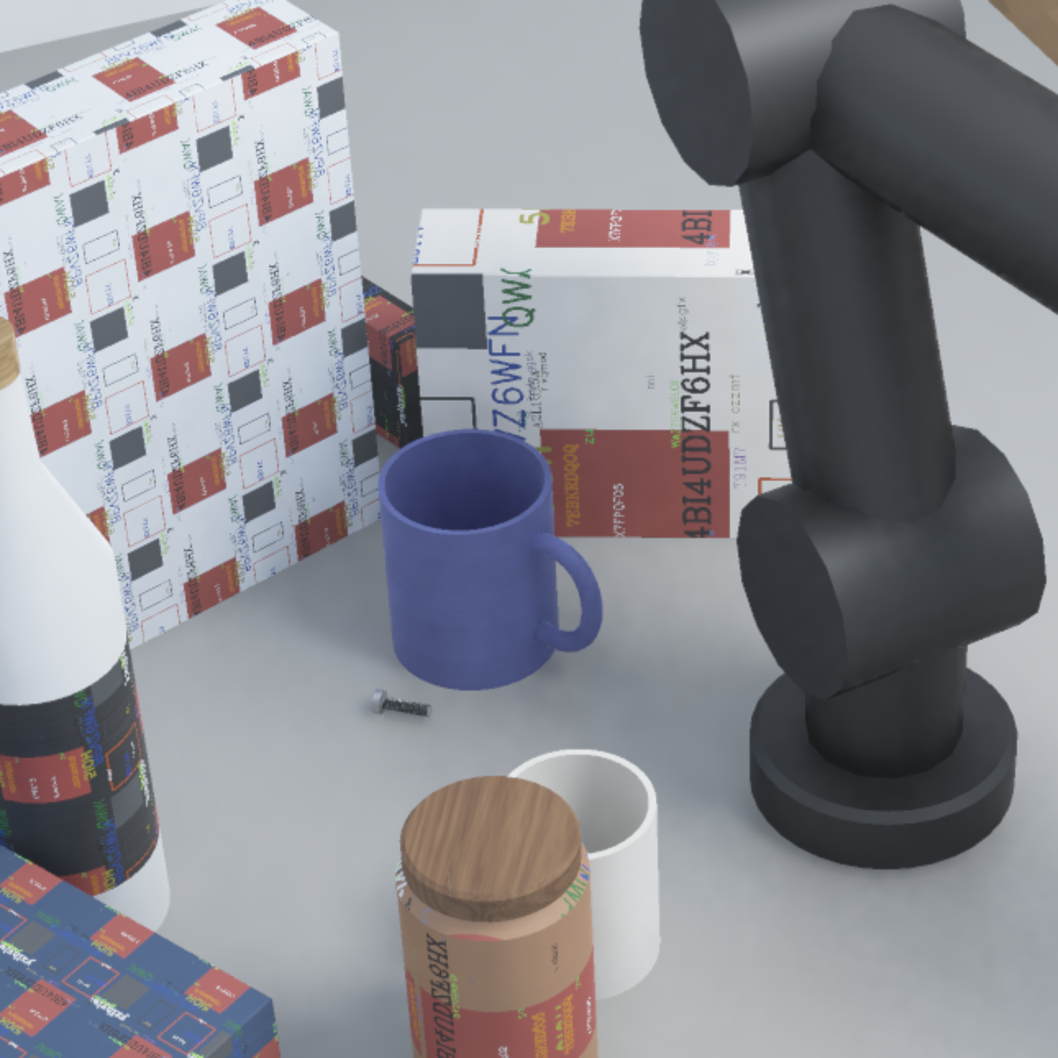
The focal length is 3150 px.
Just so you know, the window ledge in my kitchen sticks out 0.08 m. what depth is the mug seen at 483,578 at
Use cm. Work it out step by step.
Physical size ≈ 8.9 cm
Endpoints: (386, 568), (573, 549)
Size in the image = √((573 - 386)² + (568 - 549)²) = 188 px
Depth = focal length · physical size / size in the image = 3150 · 8.9 / 188 = 149.1 cm
